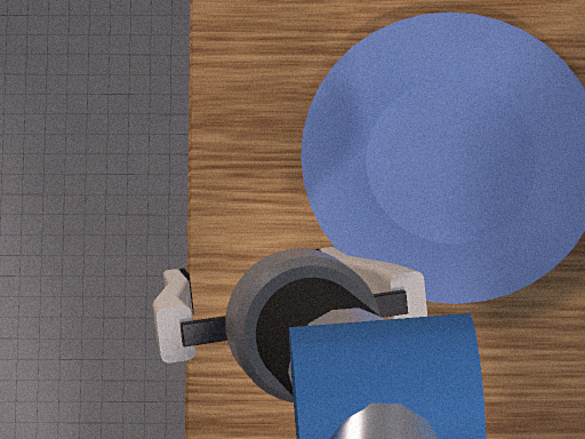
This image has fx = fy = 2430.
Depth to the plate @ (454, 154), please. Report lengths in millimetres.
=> 1427 mm
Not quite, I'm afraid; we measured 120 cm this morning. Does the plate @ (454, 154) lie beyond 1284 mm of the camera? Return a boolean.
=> False
